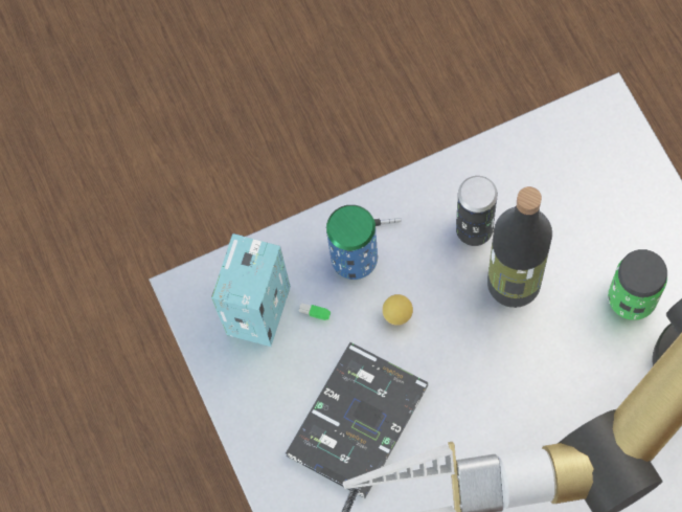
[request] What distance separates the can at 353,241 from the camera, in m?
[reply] about 1.94 metres
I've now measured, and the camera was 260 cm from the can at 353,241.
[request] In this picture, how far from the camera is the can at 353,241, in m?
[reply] 2.6 metres
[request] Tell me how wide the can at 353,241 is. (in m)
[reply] about 0.08 metres
